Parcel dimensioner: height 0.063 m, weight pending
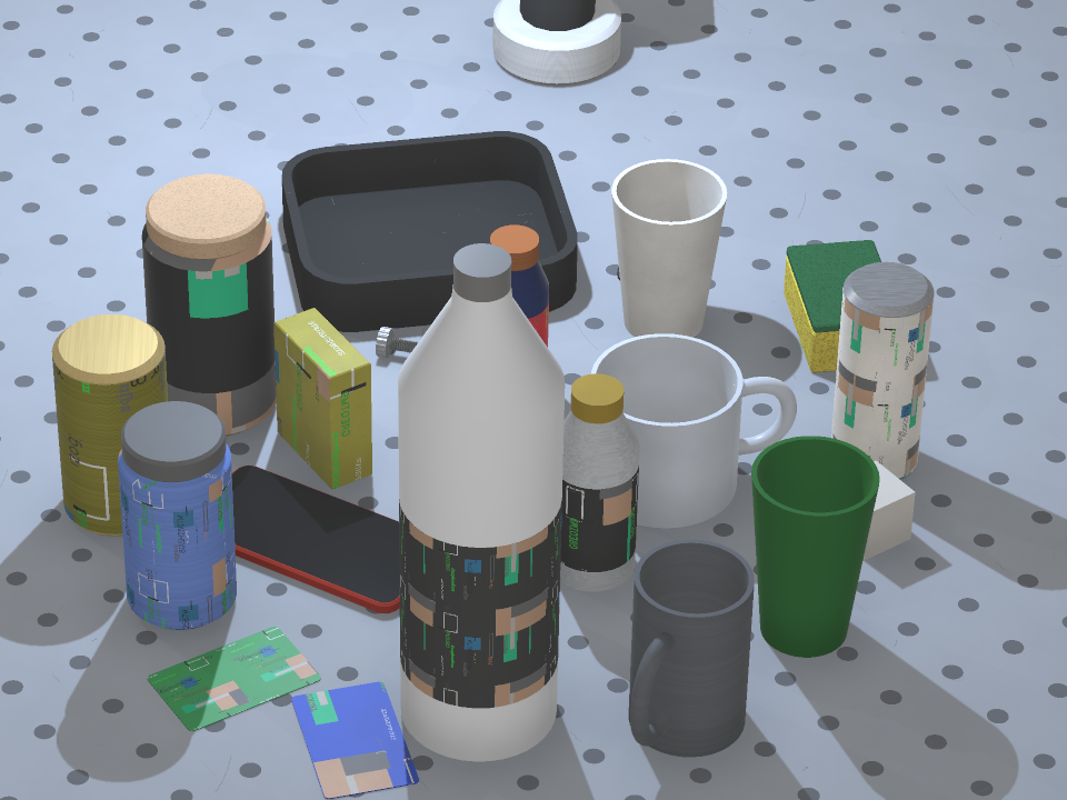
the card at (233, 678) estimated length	0.08 m
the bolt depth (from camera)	2.41 m
